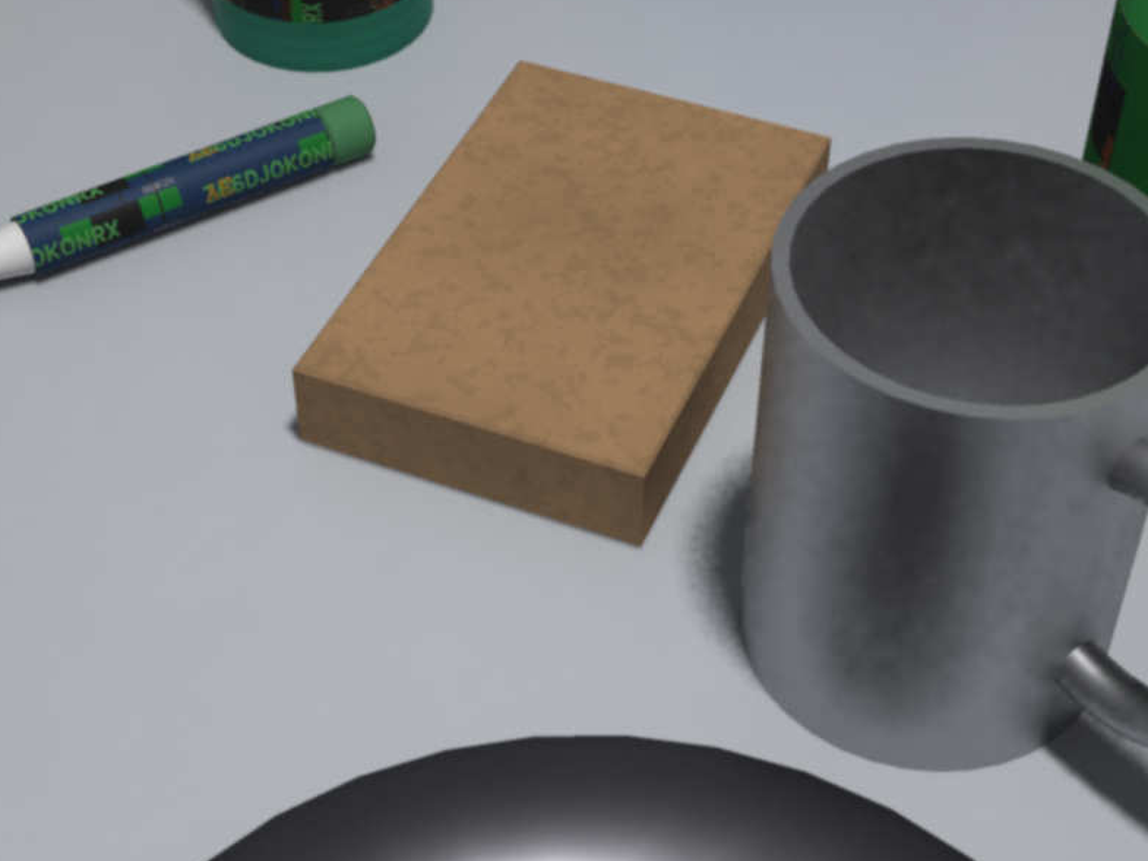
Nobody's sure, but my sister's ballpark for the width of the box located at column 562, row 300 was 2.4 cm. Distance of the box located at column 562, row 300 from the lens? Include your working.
True size: about 8.0 cm
Edges: (402, 219), (739, 362)
Apparent size = sqrt((739 - 402)^2 + (362 - 219)^2) = 366 px
Focal length: about 2220 px
Distance = focal length * true size / apparent size = 2220 * 8.0 / 366 = 48.5 cm
